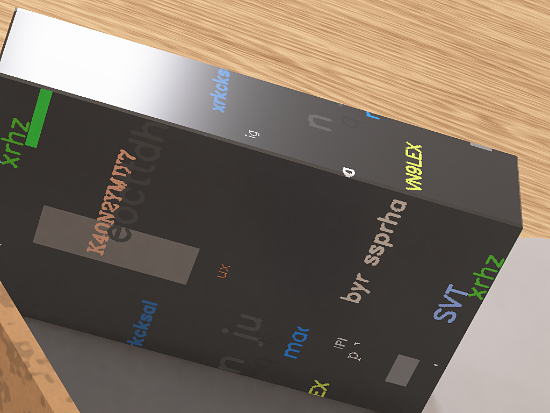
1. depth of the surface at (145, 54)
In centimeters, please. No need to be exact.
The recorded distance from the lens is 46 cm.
46
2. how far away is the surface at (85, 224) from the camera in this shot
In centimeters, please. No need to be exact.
46
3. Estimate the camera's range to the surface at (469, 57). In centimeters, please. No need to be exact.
186
